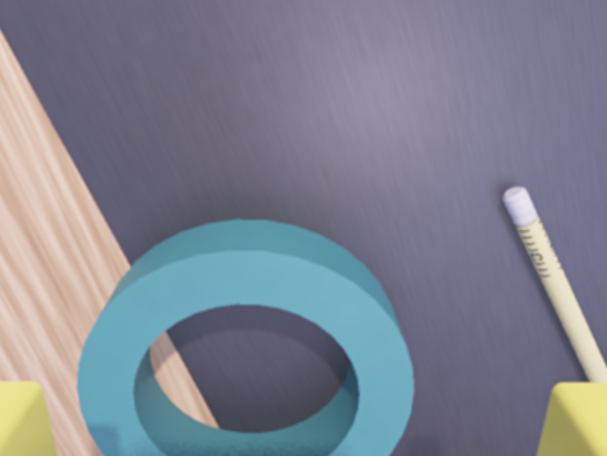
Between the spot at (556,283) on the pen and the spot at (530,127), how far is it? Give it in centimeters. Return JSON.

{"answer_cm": 5.5}

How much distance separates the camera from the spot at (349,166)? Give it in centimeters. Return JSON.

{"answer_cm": 17}

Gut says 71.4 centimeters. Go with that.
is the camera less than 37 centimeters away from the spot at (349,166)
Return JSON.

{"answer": true}

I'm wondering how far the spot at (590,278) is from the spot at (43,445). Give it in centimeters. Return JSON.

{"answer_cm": 18}

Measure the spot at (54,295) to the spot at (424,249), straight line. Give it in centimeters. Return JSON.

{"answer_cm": 13.2}

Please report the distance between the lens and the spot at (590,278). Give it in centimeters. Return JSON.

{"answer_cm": 19}

